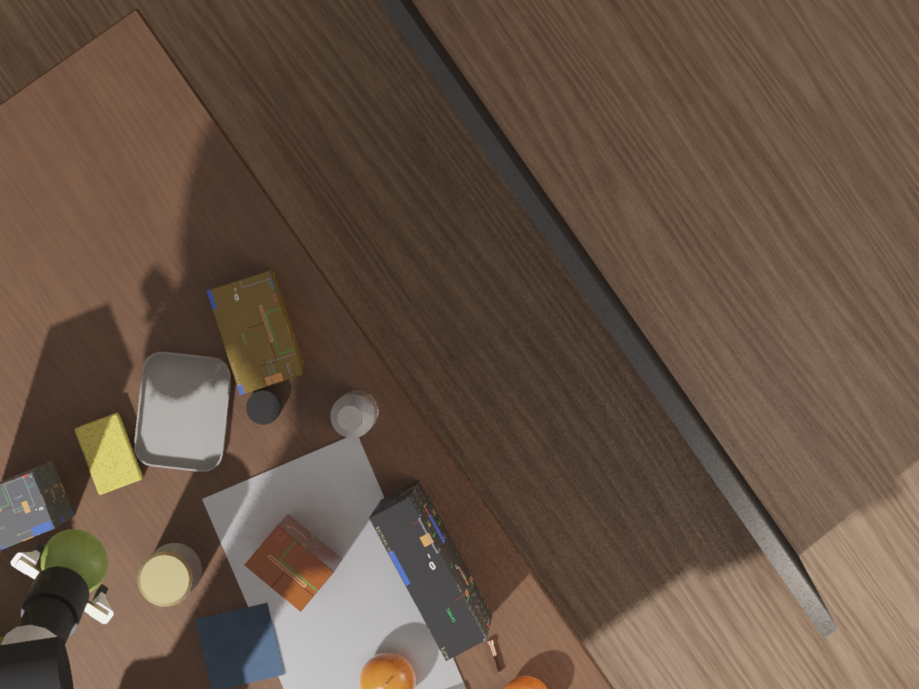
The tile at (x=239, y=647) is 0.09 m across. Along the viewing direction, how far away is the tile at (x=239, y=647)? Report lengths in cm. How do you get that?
Actual size: about 9.0 cm (from the question)
Endpoints: (204, 655), (275, 638)
Apparent size = sqrt((275 - 204)^2 + (655 - 638)^2) = 73 px
Focal length: about 4000 px
Depth = focal length * actual size / apparent size = 4000 * 9.0 / 73 = 493.2 cm
